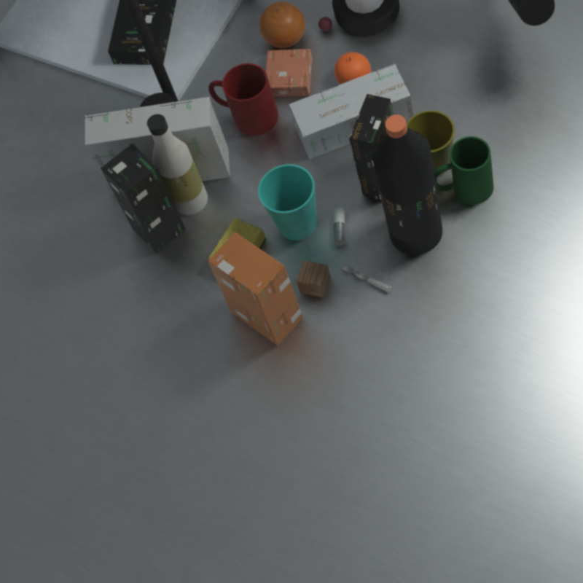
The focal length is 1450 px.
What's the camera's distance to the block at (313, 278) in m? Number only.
2.31
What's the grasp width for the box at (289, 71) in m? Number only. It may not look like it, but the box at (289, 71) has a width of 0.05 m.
0.05
